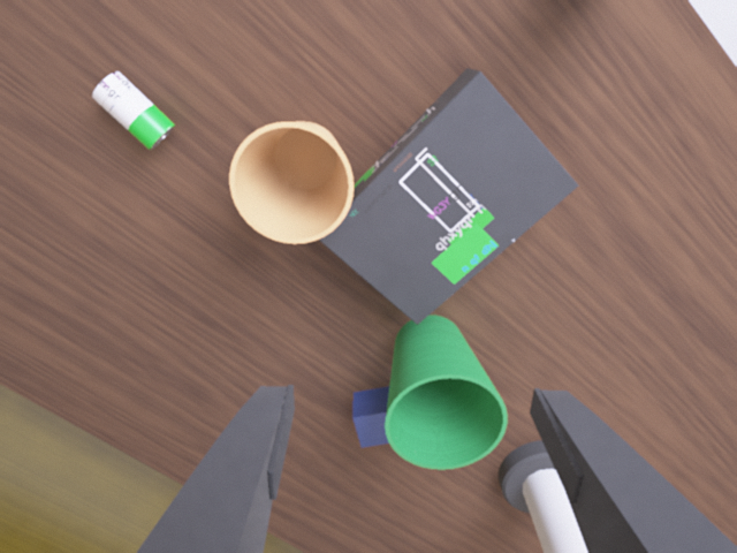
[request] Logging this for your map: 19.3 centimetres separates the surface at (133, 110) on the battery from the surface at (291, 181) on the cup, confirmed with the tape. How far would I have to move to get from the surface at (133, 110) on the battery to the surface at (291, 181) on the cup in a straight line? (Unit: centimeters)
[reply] 19.3 centimetres
